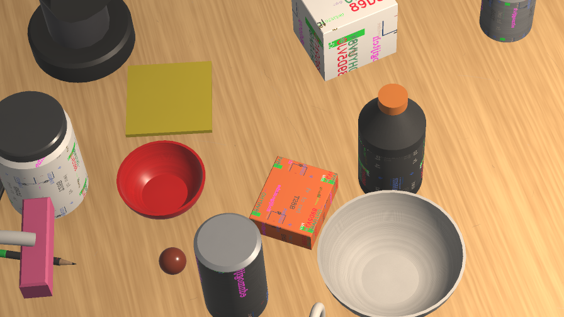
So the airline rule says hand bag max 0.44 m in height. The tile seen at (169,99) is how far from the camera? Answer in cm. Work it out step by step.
Actual size: about 9.7 cm
Edge pixels: (126, 101), (211, 96)
Apparent size = sqrt((211 - 126)^2 + (101 - 96)^2) = 85 px
Focal length: about 1360 px
Depth = focal length * actual size / apparent size = 1360 * 9.7 / 85 = 155.2 cm
